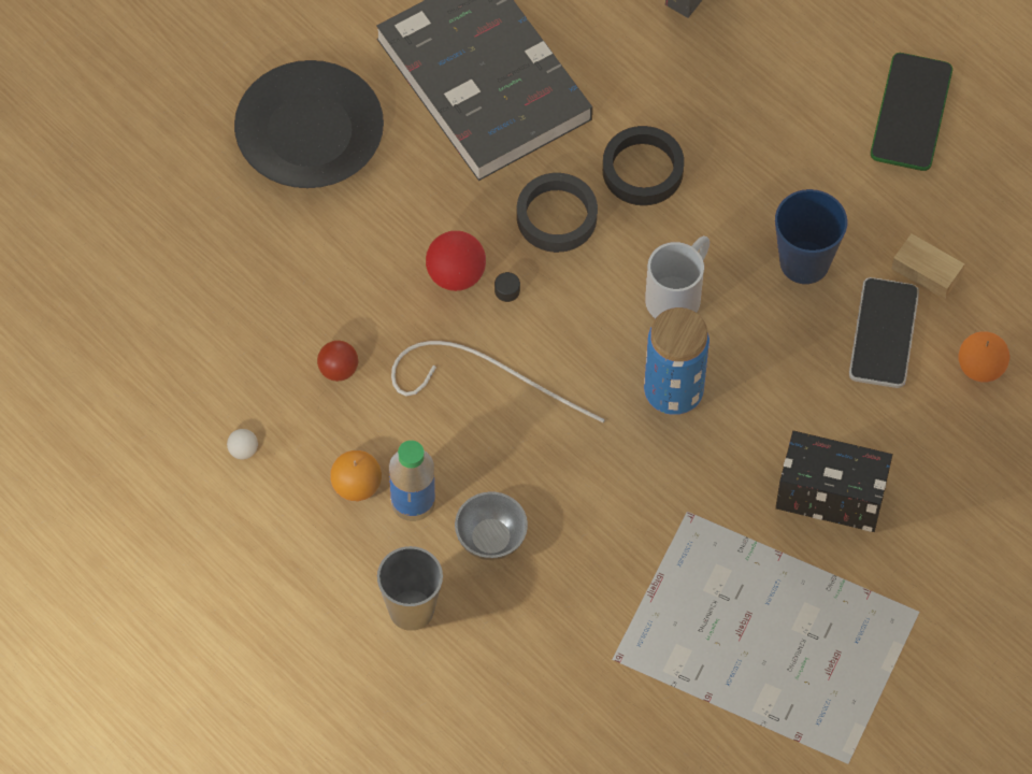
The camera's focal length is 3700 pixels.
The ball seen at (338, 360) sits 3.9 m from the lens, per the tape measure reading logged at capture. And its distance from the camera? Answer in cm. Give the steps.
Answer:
Depth = 390.0 cm (given)
No estimate is needed, so the answer is 390.0 cm.
